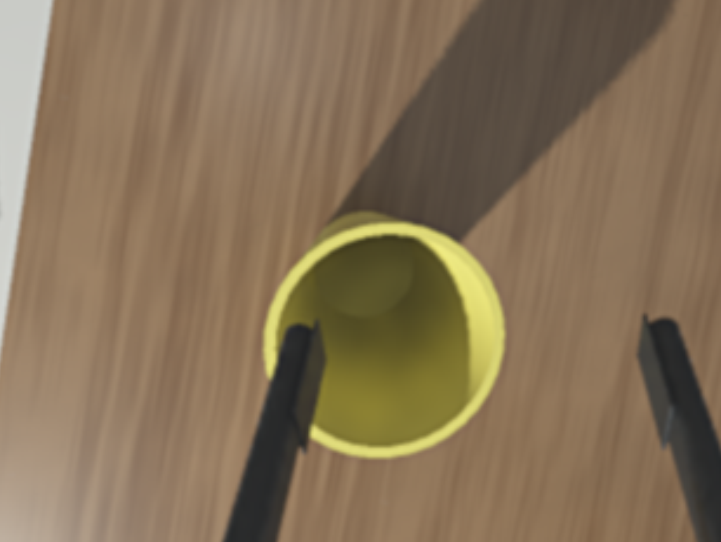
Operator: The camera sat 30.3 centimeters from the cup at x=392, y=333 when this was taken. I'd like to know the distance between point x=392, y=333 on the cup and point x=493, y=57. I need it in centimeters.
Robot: 13.4
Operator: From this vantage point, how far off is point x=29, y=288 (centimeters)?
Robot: 32
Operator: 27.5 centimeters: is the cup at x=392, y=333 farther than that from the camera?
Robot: Yes
